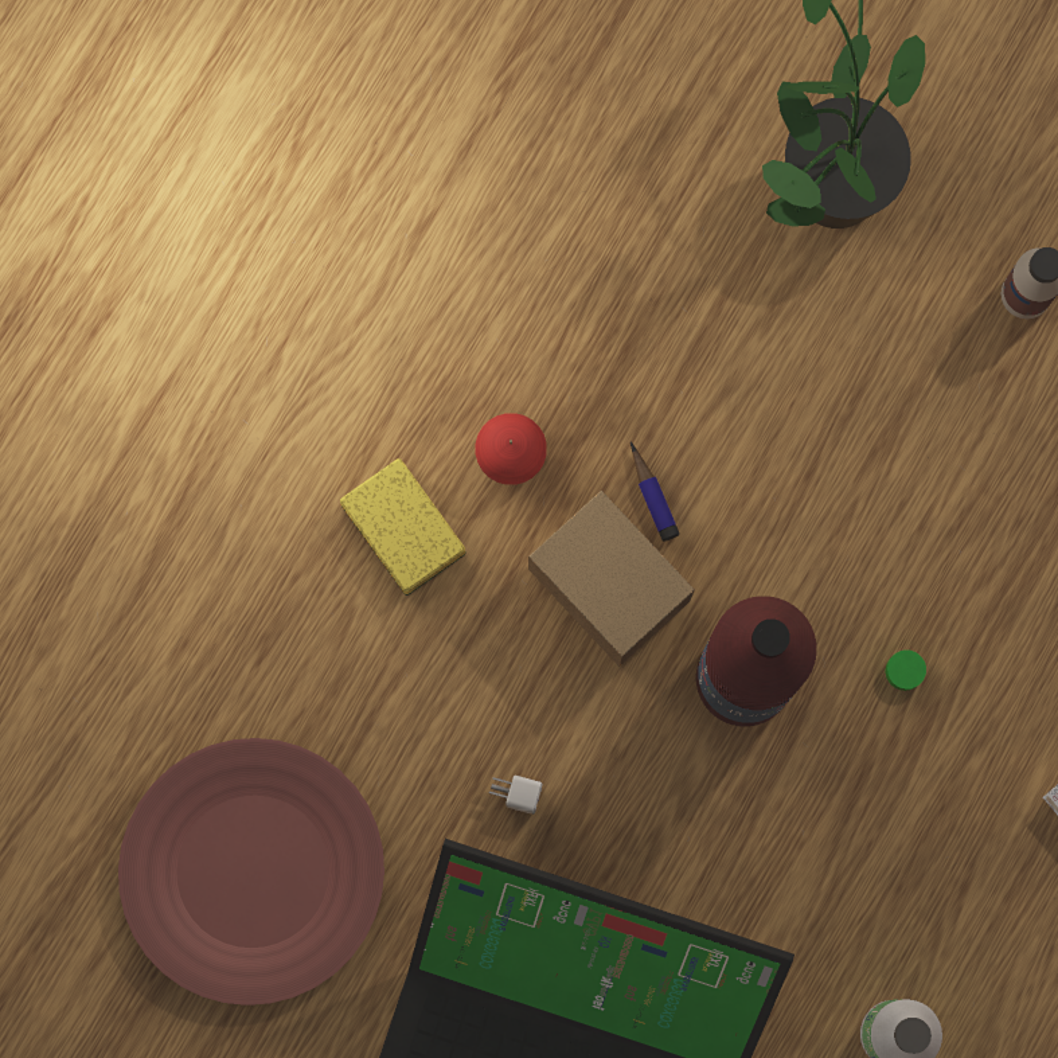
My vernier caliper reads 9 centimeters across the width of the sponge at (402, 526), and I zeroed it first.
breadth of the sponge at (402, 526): 9 centimeters
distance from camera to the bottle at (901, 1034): 347 centimeters
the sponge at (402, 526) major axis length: 14 centimeters
